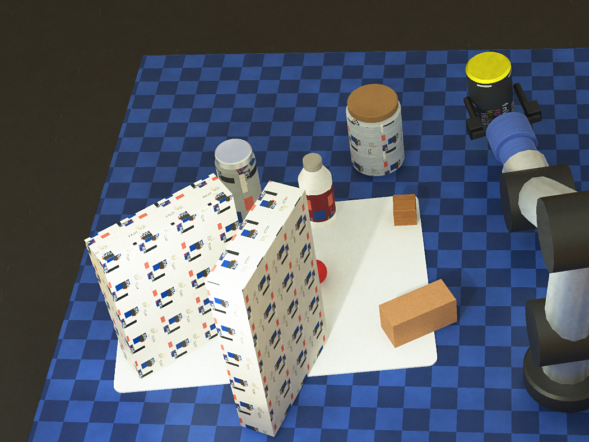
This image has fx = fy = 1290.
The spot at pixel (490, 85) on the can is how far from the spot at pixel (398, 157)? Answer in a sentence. I get 0.19 m.
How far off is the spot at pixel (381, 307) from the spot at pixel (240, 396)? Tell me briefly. Close to 0.26 m.
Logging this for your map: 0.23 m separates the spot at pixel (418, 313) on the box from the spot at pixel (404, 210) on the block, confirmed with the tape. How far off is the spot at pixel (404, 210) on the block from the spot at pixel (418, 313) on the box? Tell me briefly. Straight line: 0.23 m.
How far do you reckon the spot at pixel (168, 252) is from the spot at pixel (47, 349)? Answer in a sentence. It comes to 1.49 m.
